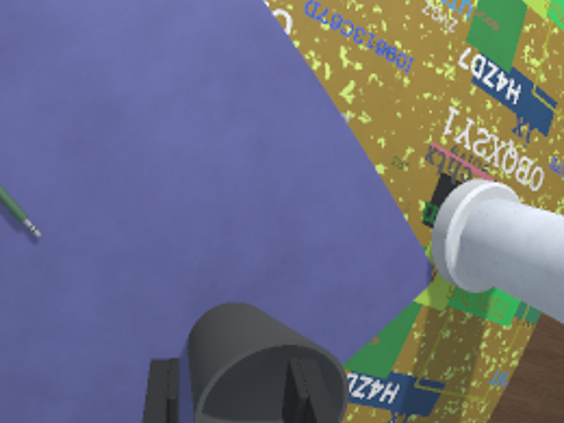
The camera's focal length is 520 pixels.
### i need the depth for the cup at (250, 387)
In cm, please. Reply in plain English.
The cup at (250, 387) has a depth from the camera of 34.5 cm.

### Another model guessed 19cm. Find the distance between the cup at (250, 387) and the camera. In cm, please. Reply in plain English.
The depth of the cup at (250, 387) is 34.5 cm.

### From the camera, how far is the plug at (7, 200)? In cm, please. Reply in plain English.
The plug at (7, 200) has a depth from the camera of 27.4 cm.

